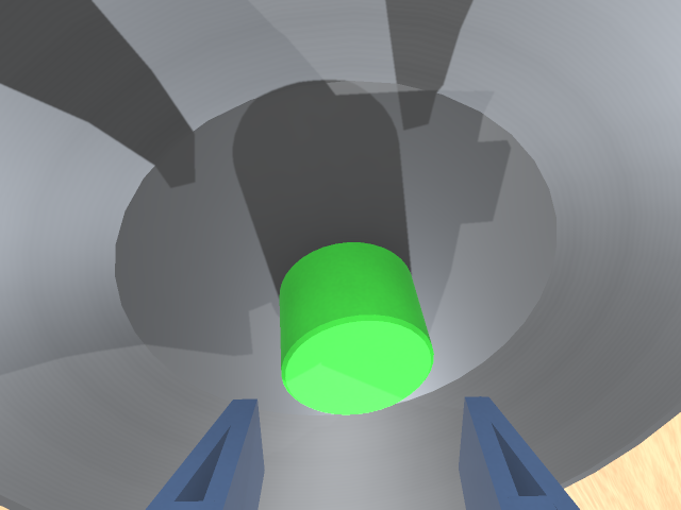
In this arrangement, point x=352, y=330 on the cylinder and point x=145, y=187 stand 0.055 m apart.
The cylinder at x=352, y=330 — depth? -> 0.121 m from the camera.
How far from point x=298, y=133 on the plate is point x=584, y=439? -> Straight line: 0.133 m.
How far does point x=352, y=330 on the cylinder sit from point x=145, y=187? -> Straight line: 0.055 m.
